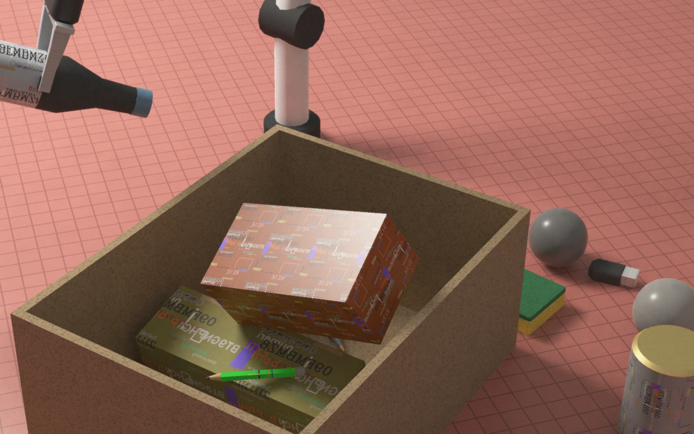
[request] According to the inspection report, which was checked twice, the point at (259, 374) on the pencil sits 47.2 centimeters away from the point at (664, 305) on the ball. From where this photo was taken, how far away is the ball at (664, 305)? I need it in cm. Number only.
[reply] 149
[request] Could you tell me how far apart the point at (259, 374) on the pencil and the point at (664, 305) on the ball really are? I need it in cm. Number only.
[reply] 47.2
